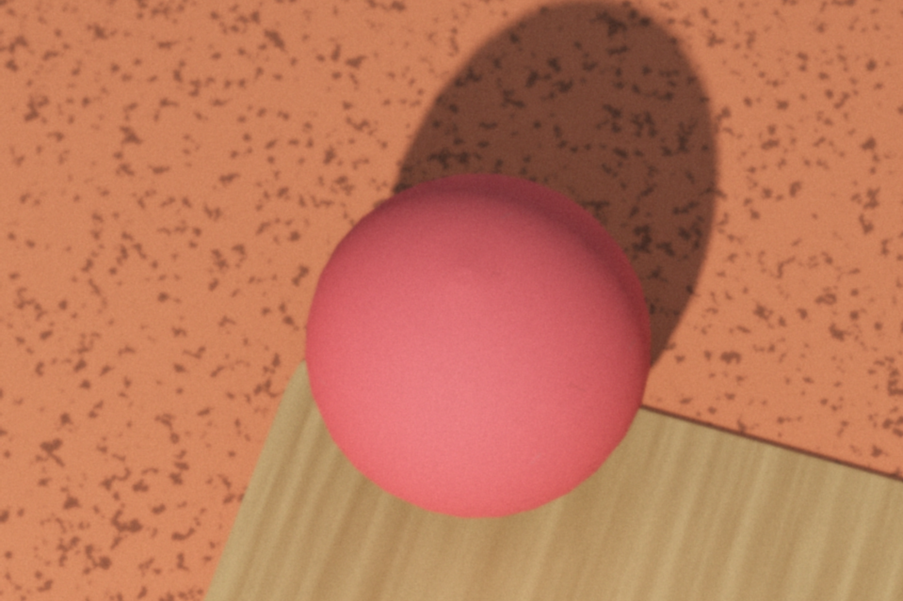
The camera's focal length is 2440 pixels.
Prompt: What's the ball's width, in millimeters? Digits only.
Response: 55

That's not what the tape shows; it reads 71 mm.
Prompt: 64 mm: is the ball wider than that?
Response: yep

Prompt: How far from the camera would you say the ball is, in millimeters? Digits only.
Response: 480

